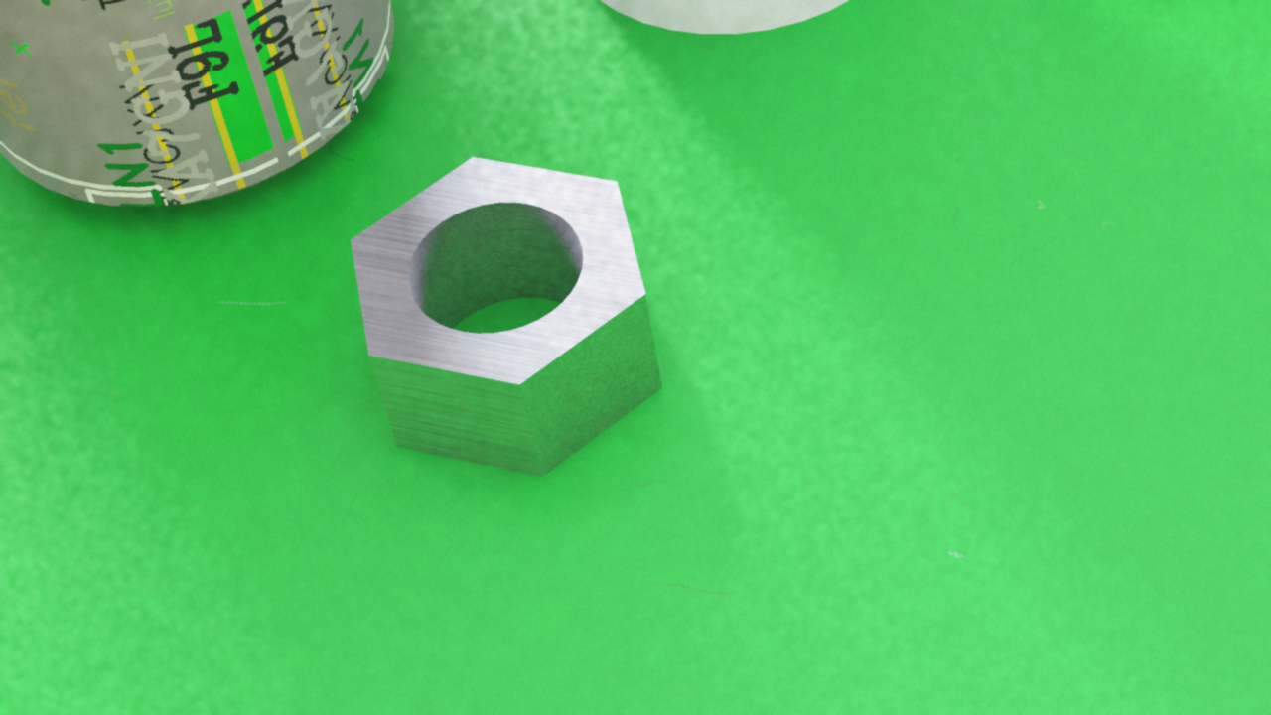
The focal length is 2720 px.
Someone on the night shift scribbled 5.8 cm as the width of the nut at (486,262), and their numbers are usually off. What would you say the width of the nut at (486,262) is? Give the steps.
Distance from the camera: about 37.0 cm
Edge pixels: (366, 342), (645, 292)
Size in pixels = sqrt((645 - 366)^2 + (342 - 292)^2) = 283 px
True size = distance from the camera * size in pixels / focal length = 37.0 * 283 / 2720 = 3.8 cm
